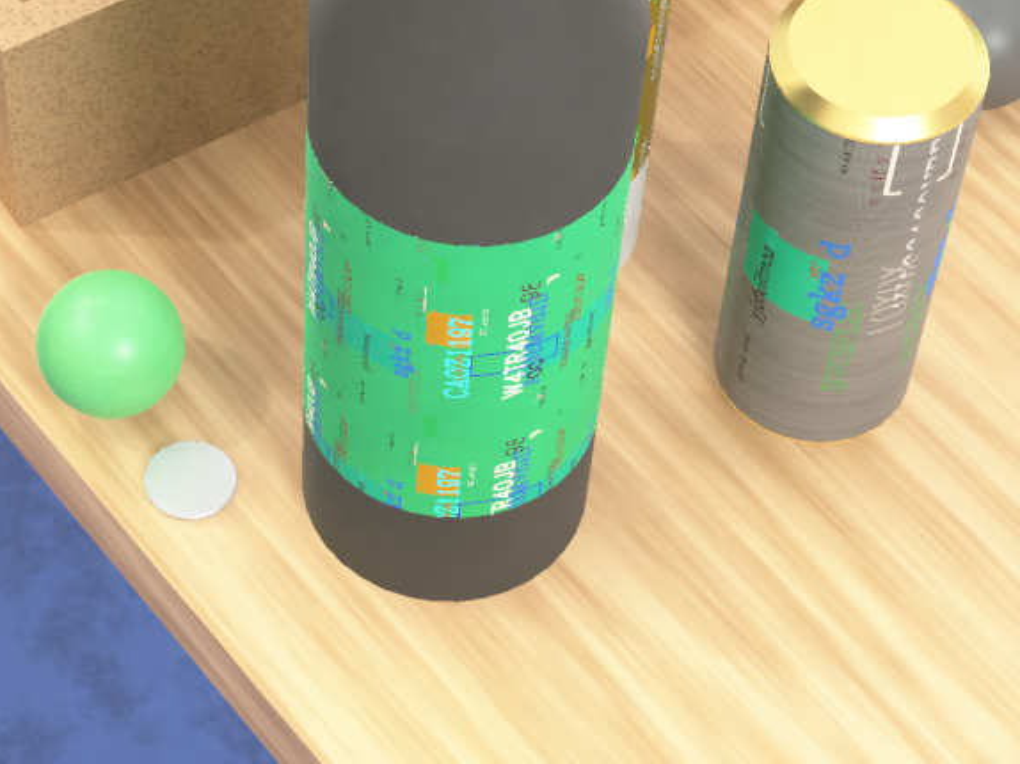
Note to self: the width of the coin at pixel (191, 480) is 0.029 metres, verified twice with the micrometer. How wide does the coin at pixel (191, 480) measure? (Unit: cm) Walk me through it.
Physical size = 2.9 cm (given)
There's nothing to calculate: the width is 2.9 cm.
